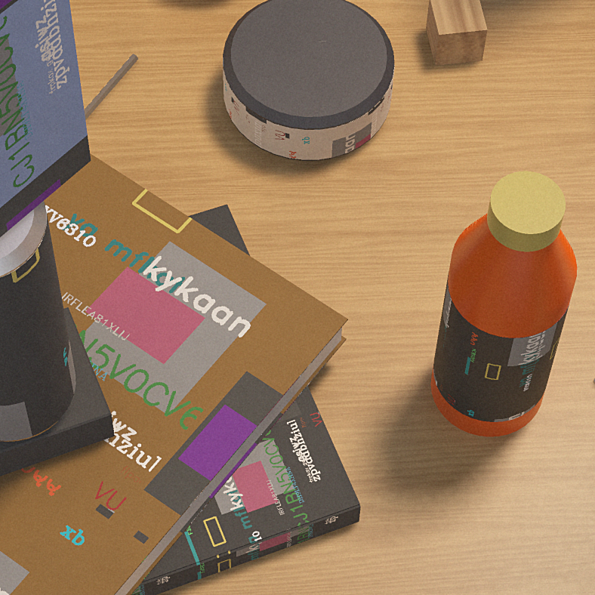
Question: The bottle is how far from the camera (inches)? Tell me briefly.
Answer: Depth: 29.8 in.

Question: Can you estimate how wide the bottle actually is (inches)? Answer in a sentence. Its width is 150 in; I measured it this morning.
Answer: I think there's been a mix-up: it looks like 2 in, not 150 in.

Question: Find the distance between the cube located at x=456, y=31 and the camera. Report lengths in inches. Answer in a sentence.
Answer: The camera is 37.1 in from the cube located at x=456, y=31.

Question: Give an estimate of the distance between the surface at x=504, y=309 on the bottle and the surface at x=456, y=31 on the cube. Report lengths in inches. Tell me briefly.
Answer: roughly 9.1 in

